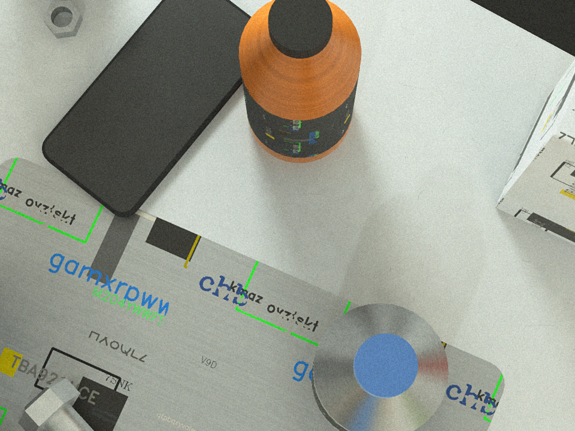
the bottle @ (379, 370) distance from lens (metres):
0.654
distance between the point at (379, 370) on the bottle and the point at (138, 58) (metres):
0.264
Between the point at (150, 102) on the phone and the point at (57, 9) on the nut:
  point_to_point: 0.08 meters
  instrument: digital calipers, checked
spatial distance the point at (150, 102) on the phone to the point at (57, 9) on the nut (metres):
0.08
